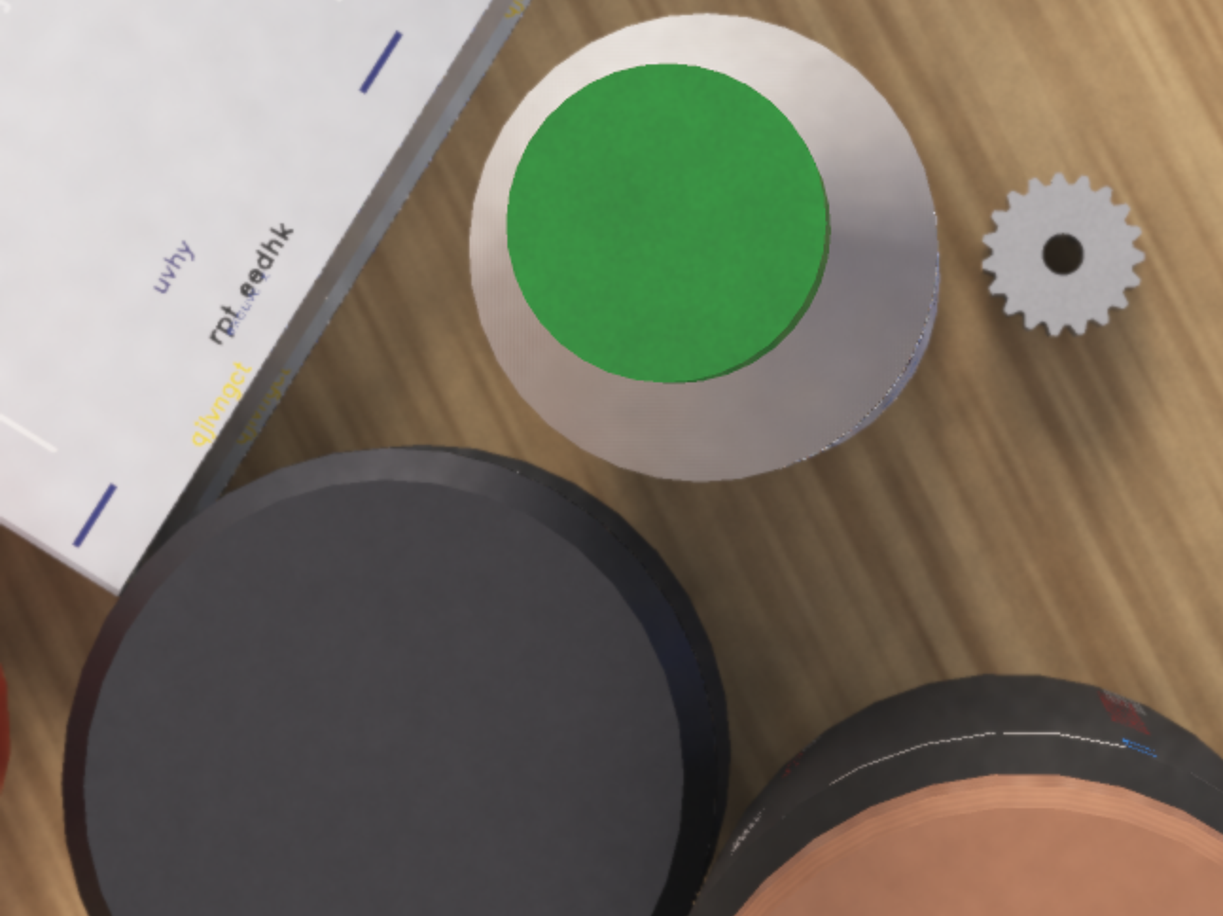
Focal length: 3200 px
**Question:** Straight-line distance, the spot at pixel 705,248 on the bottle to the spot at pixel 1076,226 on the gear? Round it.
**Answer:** 14 centimeters

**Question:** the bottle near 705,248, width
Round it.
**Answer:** 5 centimeters

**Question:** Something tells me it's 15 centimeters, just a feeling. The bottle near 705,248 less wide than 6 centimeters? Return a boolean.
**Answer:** true

